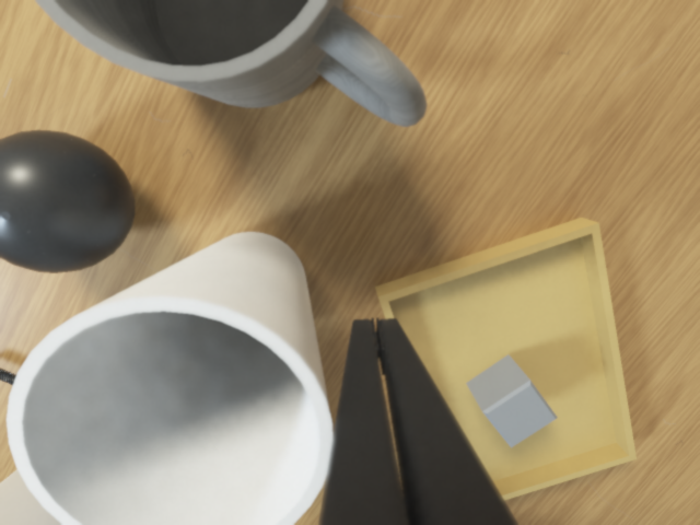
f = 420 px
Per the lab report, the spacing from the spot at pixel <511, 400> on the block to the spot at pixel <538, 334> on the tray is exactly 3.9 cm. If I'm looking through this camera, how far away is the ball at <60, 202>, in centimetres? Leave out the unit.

13.3

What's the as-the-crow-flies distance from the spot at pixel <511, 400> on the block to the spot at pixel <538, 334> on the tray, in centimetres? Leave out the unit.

3.9

